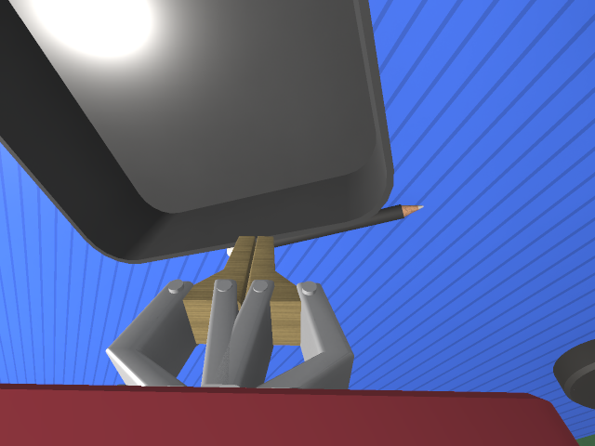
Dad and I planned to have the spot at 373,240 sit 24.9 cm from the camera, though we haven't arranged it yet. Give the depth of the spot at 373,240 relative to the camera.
22.1 cm
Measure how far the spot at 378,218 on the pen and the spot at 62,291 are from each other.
33.1 cm
